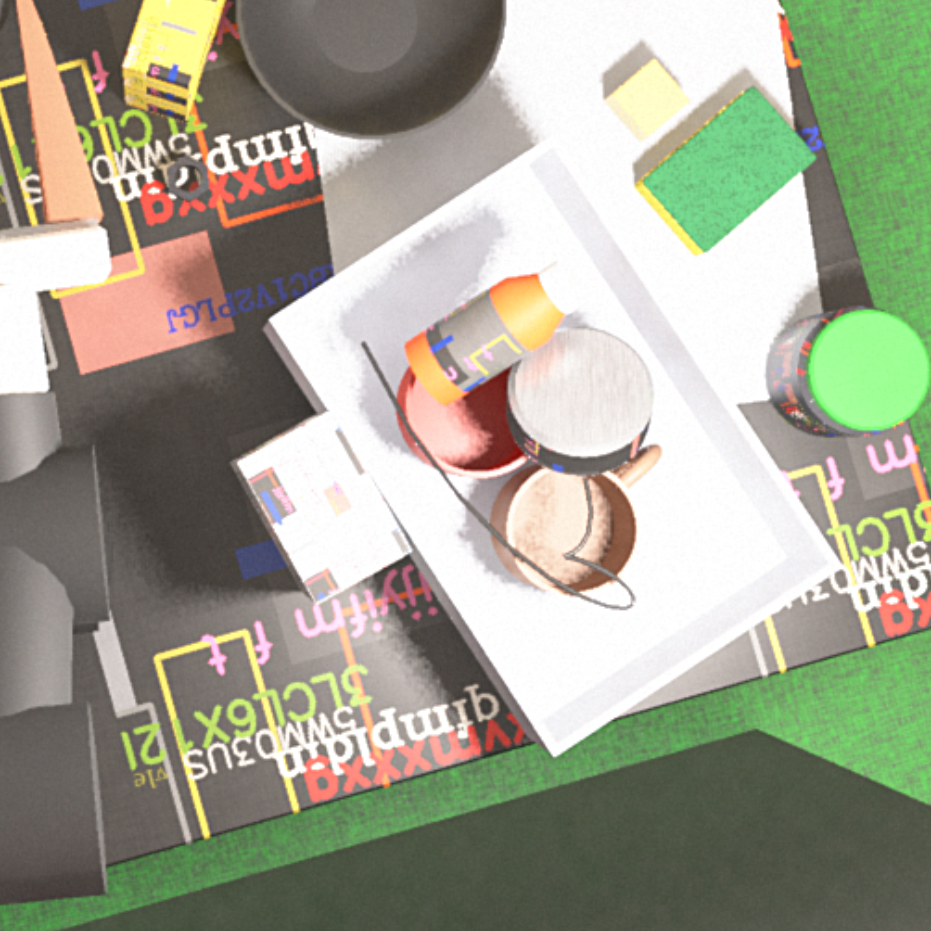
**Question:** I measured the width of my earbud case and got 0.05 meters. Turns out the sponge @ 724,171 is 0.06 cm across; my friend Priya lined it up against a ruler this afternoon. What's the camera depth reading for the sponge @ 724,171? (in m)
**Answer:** 1.78 meters

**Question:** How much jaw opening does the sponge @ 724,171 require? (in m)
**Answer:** 0.06 cm can't be right. It looks like about 0.06 meters.

